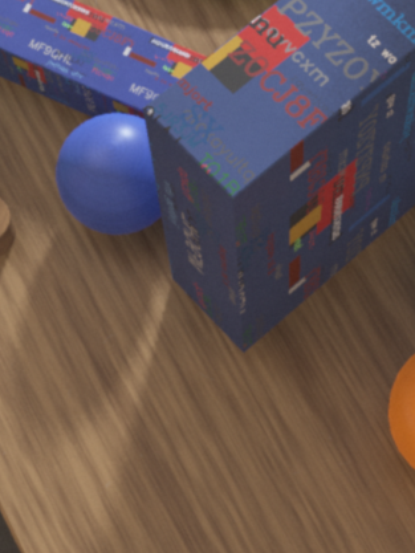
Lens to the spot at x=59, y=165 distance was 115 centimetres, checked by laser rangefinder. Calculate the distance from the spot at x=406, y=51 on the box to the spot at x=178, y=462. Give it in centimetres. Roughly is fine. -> Approx. 36 centimetres.
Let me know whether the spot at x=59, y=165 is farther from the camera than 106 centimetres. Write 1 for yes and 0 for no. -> 1
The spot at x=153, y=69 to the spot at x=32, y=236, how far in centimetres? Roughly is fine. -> Approx. 16 centimetres.
